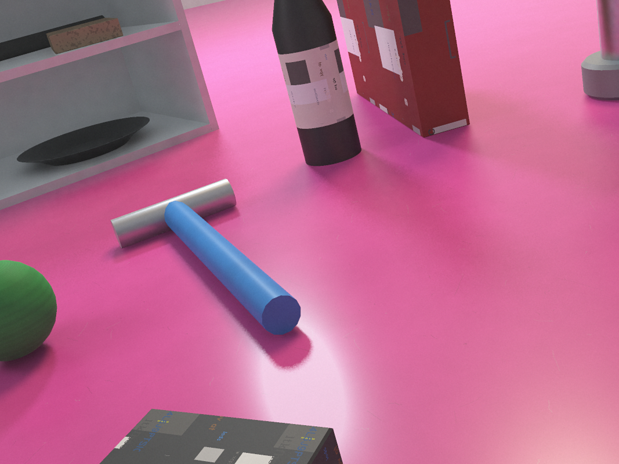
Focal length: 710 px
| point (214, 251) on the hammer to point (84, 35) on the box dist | 522 millimeters |
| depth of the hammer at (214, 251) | 509 millimeters |
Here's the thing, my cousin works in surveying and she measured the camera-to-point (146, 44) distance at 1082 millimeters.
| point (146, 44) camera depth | 1082 millimeters |
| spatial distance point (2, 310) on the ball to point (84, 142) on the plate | 659 millimeters |
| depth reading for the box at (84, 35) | 906 millimeters |
